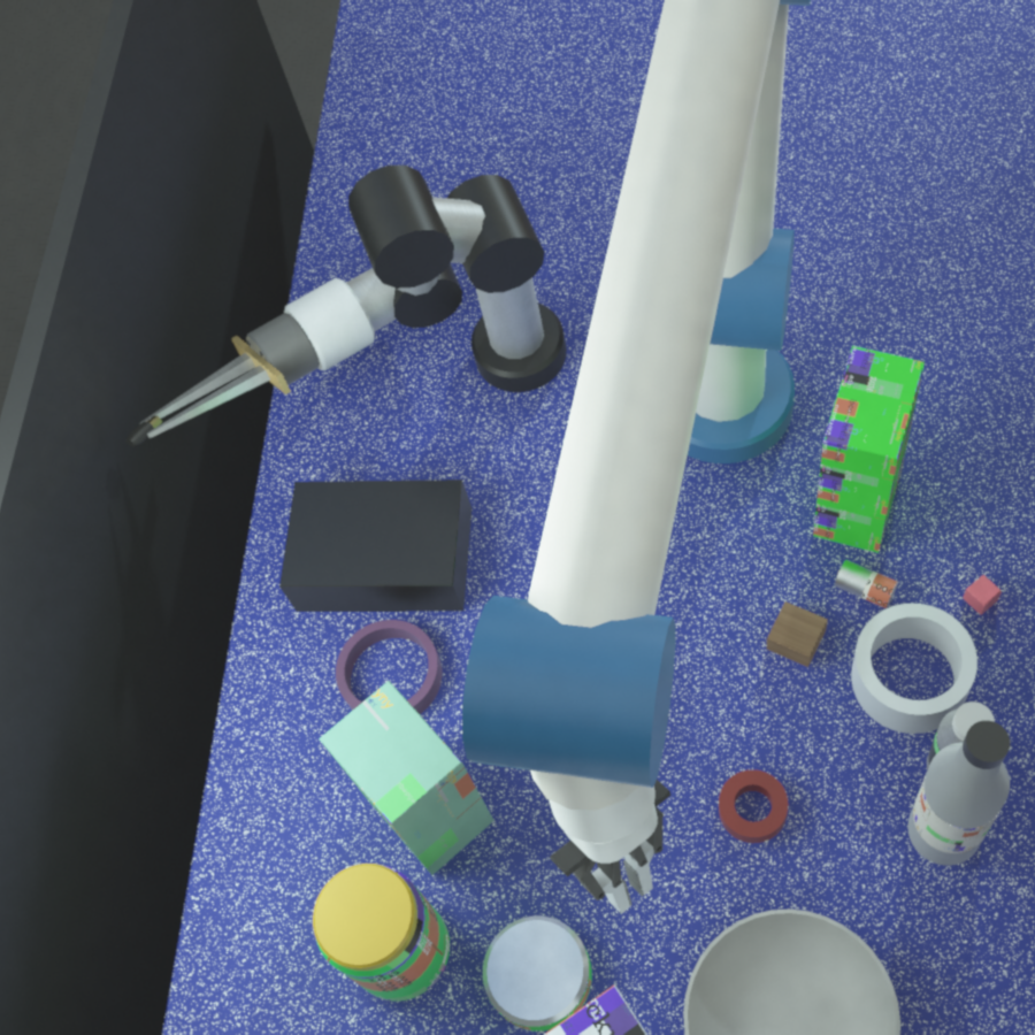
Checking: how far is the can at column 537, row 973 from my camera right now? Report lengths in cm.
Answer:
About 114.1 cm.
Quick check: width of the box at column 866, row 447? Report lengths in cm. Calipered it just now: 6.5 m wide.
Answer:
6.5 m can't be right. It looks like about 6.5 cm.
